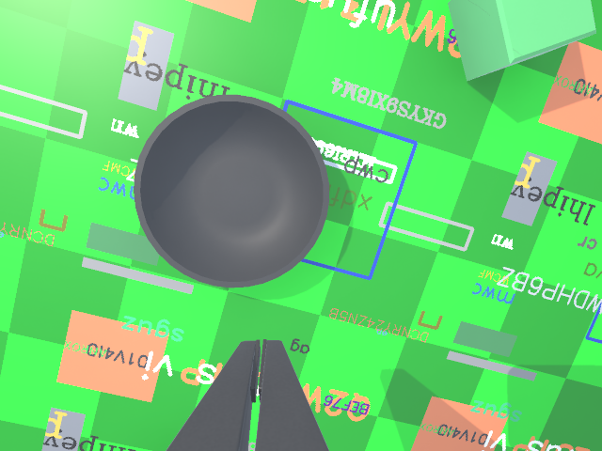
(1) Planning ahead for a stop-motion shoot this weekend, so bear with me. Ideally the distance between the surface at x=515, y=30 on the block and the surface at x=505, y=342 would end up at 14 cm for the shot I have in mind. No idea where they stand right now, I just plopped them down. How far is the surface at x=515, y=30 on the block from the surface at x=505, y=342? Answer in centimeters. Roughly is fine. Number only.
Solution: 17
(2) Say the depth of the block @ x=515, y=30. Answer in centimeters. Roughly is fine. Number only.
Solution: 16
